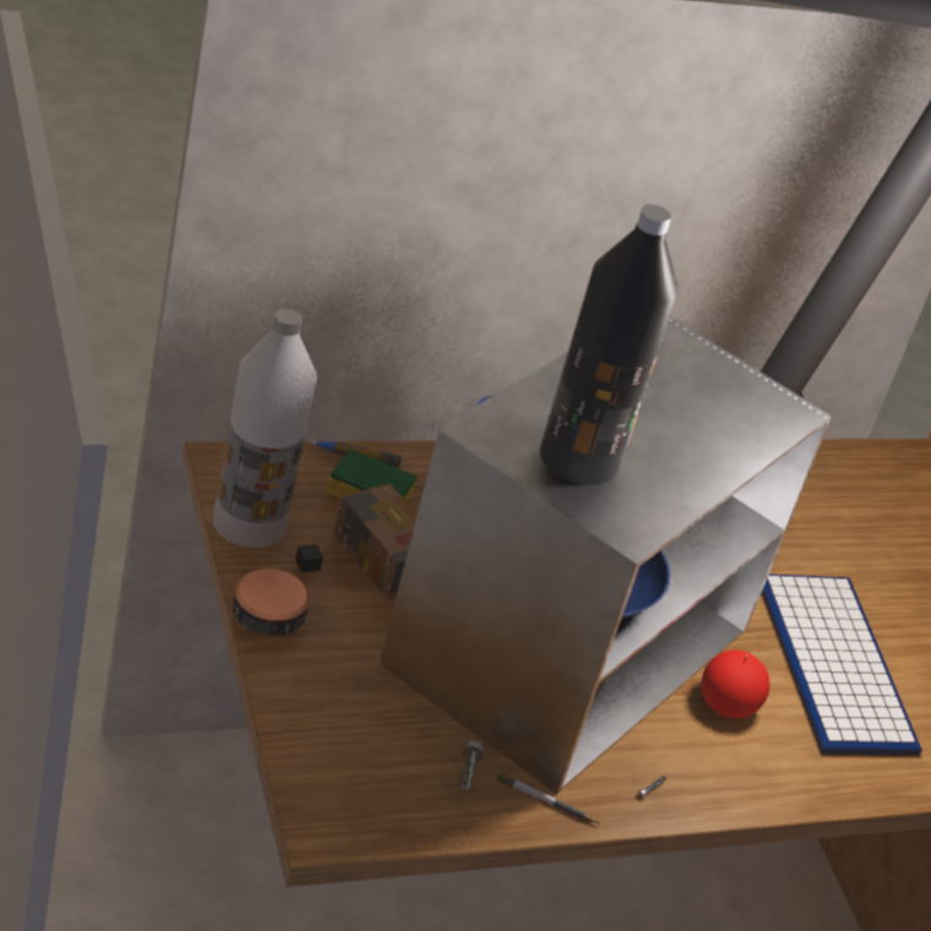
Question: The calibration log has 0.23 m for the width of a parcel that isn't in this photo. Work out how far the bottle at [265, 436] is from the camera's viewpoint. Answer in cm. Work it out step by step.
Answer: Physical size ≈ 8.5 cm
Edges: (231, 421), (304, 434)
Apparent size = √((304 - 231)² + (434 - 421)²) = 74 px
Focal length ≈ 2050 px
Distance from the camera = focal length · physical size / apparent size = 2050 · 8.5 / 74 = 235.5 cm
